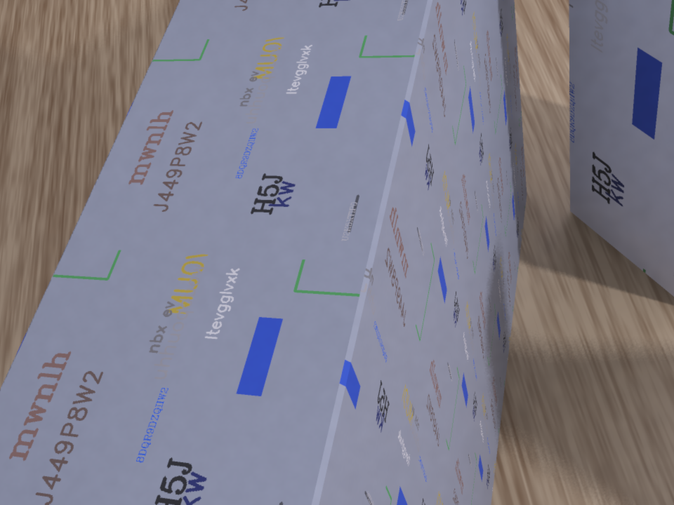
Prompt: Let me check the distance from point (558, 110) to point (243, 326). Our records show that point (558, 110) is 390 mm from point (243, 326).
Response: I get 390 mm.

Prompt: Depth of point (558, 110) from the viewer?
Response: It's 518 mm away.

